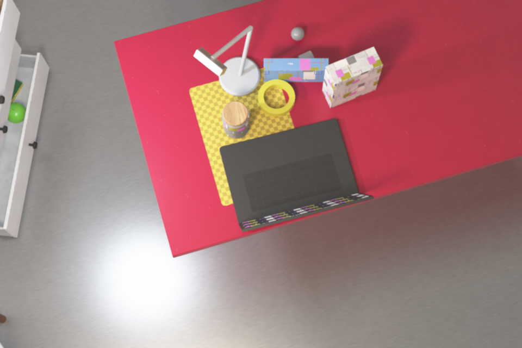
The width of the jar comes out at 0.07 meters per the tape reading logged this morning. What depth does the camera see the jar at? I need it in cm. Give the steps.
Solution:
Real size ≈ 7.0 cm (as stated)
Endpoints: (222, 120), (249, 118)
Apparent size = √((249 − 222)² + (120 − 118)²) = 27 px
Focal length ≈ 930 px
Depth = focal length × real size / apparent size = 930 × 7.0 / 27 = 241.1 cm
